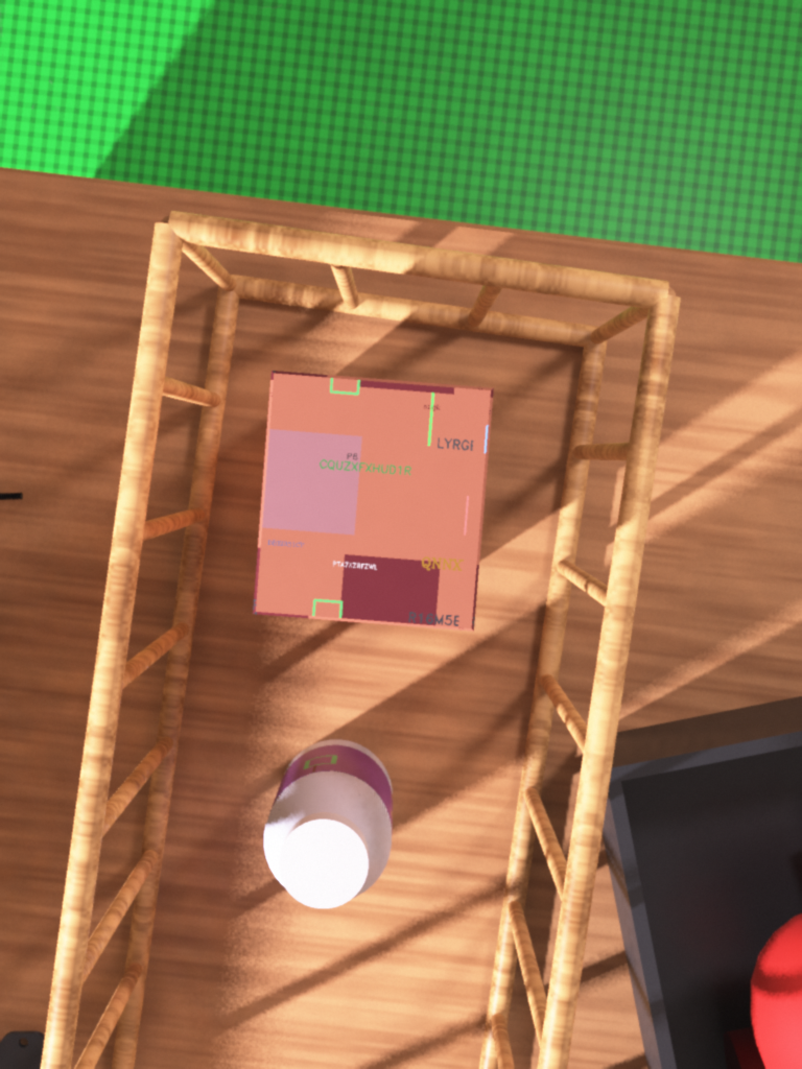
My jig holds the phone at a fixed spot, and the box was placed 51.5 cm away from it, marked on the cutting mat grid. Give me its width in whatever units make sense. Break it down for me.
Depth ≈ 51.5 cm, as given
Edges: (262, 492), (482, 509)
Apparent size = sqrt((482 - 262)^2 + (509 - 492)^2) = 221 px
Focal length ≈ 1900 px
Physical size = depth * apparent size / focal length = 51.5 * 221 / 1900 = 6.0 cm
